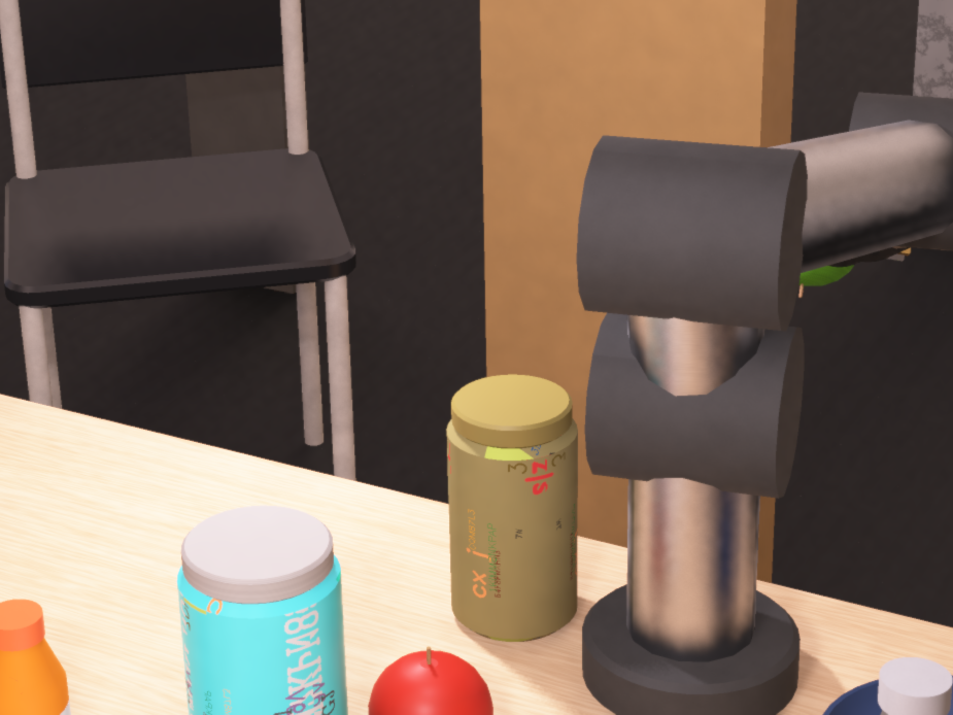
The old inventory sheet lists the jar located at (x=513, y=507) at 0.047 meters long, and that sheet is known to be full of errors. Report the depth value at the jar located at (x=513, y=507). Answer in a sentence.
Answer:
I'd say 1.289 meters.
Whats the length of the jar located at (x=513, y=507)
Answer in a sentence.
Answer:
It comes to about 0.161 meters.
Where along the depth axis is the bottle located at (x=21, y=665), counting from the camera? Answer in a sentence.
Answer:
I'd estimate 1.13 meters.
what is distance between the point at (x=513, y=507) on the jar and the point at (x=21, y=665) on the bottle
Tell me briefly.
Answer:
0.32 meters or so.
